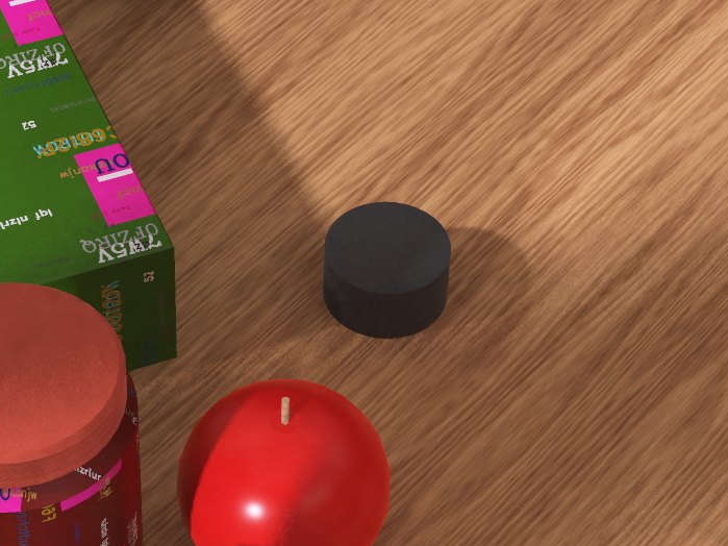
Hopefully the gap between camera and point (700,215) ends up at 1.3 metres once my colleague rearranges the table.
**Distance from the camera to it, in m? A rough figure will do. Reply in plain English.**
In camera coordinates, point (700,215) has a depth of 1.04 metres.

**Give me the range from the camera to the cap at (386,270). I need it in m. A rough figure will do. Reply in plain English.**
In camera coordinates, the cap at (386,270) has a depth of 0.99 metres.

